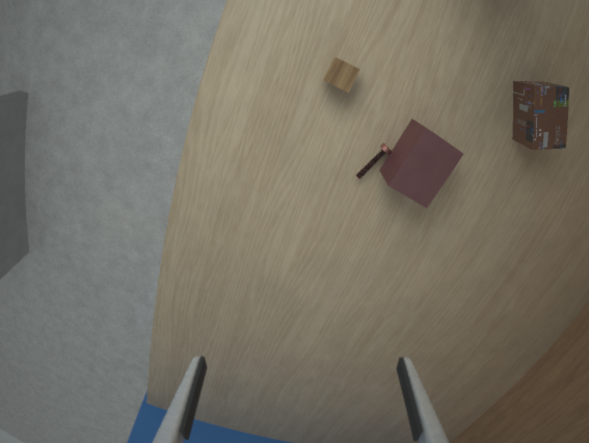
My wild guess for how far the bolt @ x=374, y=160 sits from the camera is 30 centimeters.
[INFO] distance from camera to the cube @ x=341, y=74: 34 centimeters
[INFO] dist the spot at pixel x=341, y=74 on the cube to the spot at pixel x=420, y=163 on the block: 13 centimeters
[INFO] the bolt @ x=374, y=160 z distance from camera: 40 centimeters
